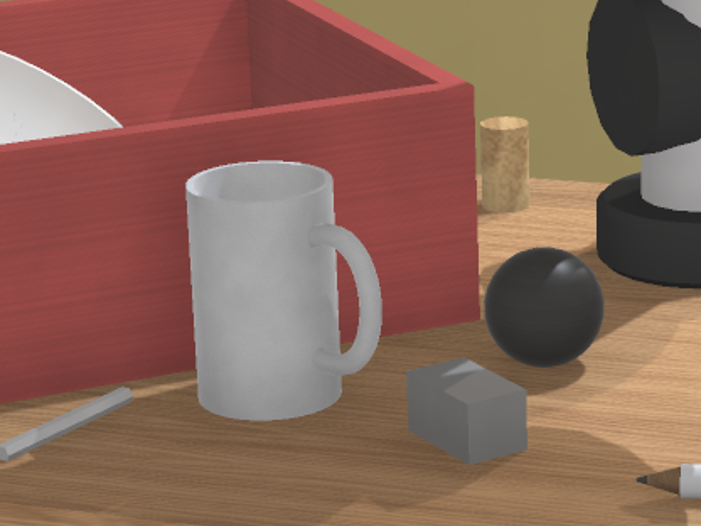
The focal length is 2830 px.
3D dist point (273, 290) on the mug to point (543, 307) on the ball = 0.13 meters
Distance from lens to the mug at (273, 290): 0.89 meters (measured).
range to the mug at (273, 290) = 0.89 meters
